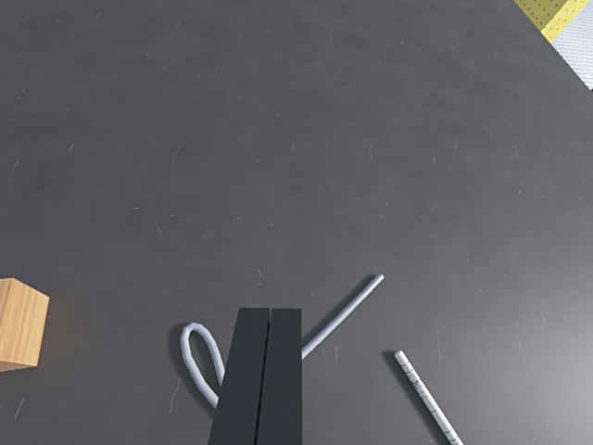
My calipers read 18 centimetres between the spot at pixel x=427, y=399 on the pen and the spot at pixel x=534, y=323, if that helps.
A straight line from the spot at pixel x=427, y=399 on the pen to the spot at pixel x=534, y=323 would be 18 centimetres long.
